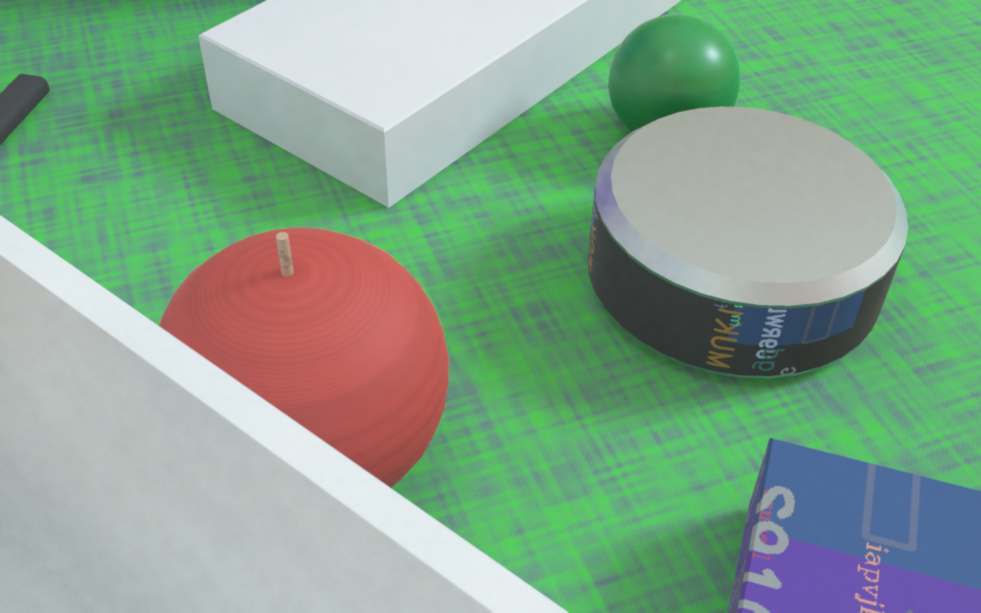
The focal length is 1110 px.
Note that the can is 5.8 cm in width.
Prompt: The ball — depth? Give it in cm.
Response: 24.8 centimetres from the camera.

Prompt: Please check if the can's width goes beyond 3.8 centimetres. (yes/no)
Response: yes

